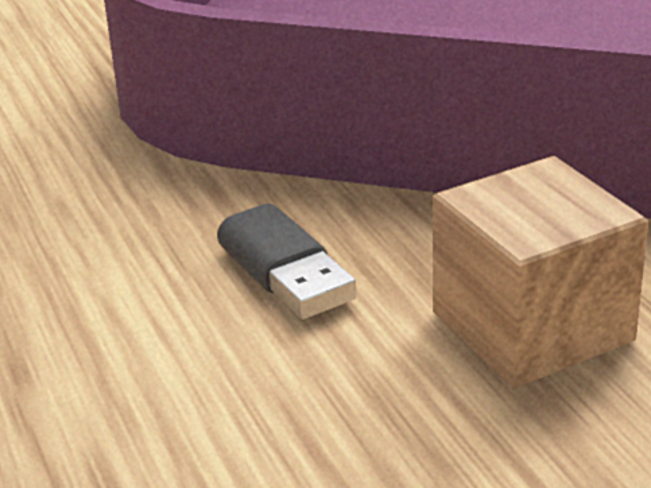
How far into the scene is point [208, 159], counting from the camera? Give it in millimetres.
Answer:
294 millimeters.
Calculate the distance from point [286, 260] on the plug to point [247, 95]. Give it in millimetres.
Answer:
50 millimeters.
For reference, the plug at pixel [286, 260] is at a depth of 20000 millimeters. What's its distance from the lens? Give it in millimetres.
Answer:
It looks closer to 247 millimeters, so I'd double-check that 20000 millimeters.
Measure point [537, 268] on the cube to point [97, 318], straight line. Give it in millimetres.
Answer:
85 millimeters.
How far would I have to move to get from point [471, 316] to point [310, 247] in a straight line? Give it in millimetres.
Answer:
37 millimeters.
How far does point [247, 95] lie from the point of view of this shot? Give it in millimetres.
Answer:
281 millimeters.
